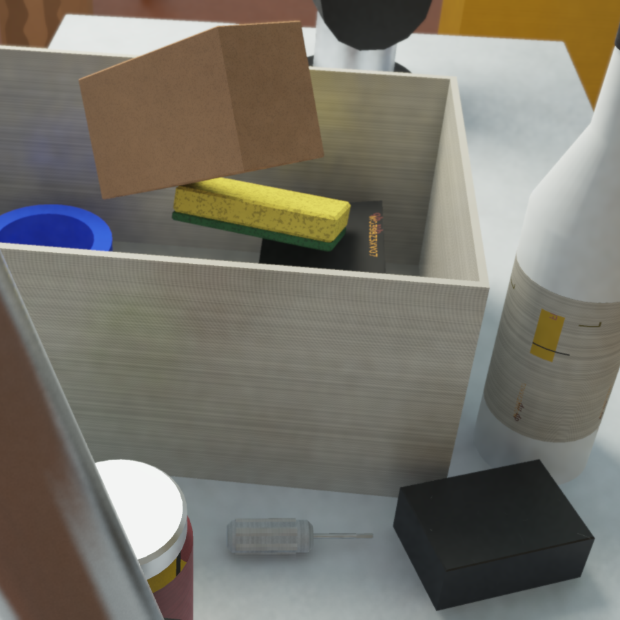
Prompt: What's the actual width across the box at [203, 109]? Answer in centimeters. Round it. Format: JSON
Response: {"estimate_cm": 8}

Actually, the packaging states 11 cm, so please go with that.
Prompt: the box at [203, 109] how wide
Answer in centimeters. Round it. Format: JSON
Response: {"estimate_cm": 11}

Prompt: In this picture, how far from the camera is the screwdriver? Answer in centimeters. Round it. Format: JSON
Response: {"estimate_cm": 80}

